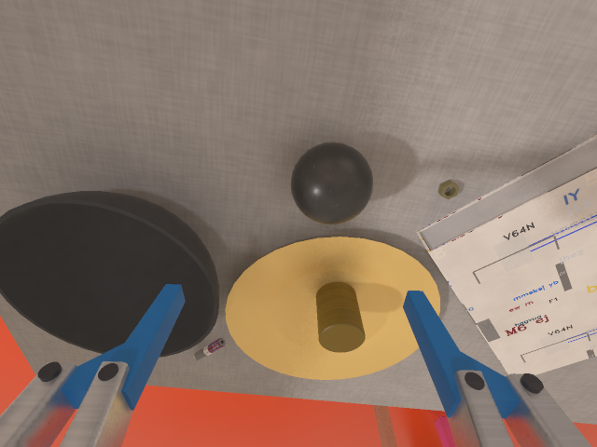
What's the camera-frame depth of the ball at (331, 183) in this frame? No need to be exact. ~17 cm.
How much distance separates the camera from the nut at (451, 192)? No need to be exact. ~23 cm.
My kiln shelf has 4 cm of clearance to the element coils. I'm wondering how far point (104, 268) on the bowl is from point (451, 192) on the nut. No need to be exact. ~32 cm.
